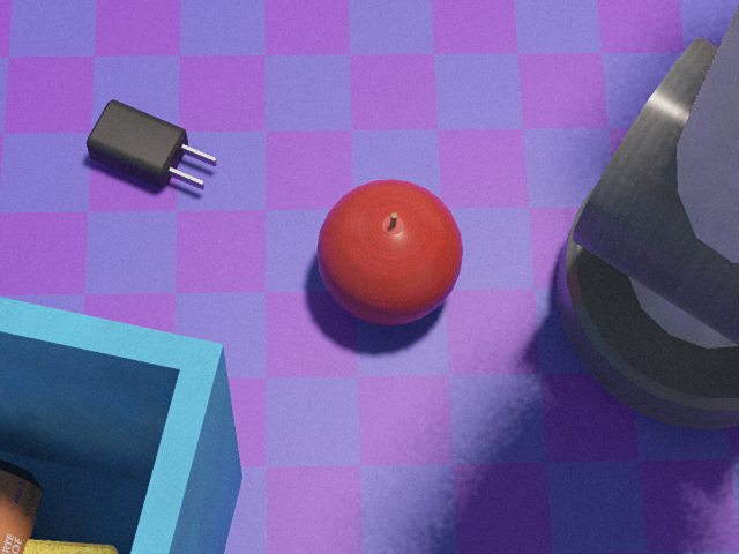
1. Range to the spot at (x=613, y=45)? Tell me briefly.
The distance between the lens and the spot at (x=613, y=45) is 77.6 centimeters.
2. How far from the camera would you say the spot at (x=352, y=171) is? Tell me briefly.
Along the camera's viewing axis, the spot at (x=352, y=171) is 74.7 centimeters out.
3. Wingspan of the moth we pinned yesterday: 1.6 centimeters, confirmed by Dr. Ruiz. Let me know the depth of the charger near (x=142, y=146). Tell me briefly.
The camera is separated from the charger near (x=142, y=146) by 72.8 centimeters.
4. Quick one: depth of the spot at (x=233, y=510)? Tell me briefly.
In camera coordinates, the spot at (x=233, y=510) has a depth of 68.3 centimeters.
